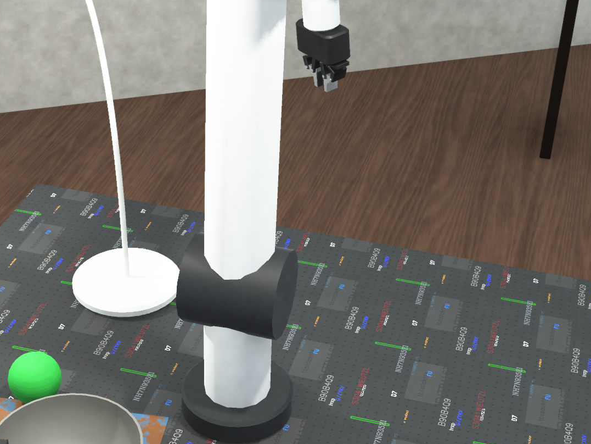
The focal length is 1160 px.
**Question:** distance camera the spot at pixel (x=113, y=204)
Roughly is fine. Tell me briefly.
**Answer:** It's 1.9 m away.

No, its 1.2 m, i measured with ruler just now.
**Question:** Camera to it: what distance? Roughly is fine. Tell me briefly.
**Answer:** 1.2 m from the camera.

